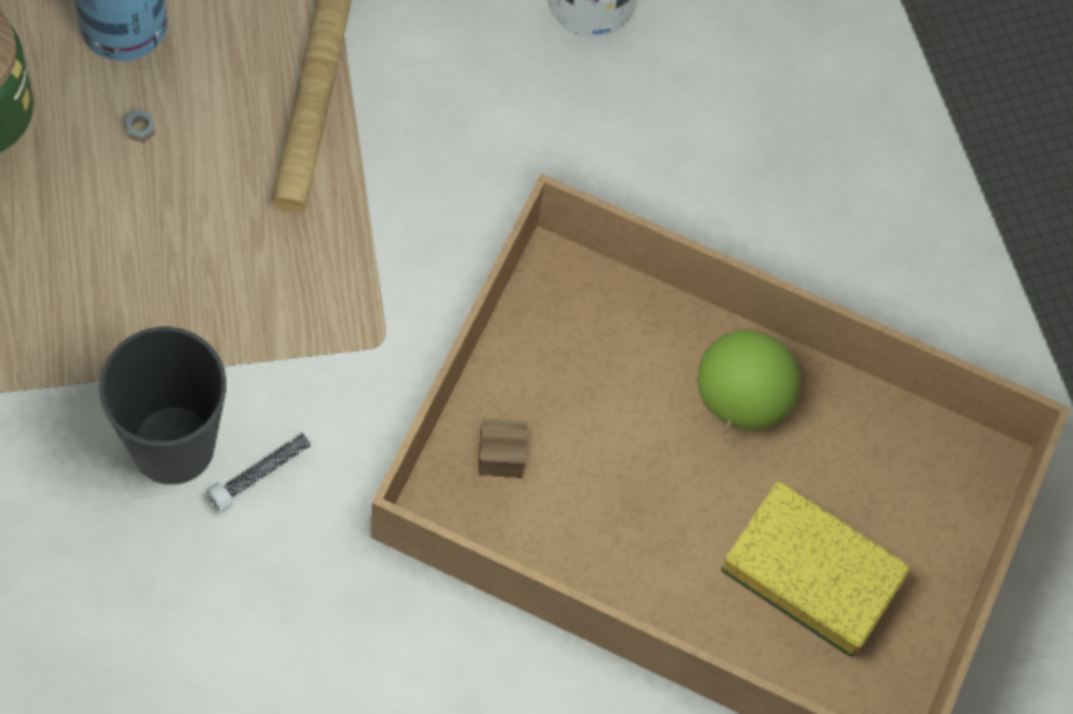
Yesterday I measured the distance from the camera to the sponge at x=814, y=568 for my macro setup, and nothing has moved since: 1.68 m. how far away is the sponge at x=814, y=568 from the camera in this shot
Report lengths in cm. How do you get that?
Depth ~ 168.0 cm, as given
No estimate is needed, so the answer is 168.0 cm.
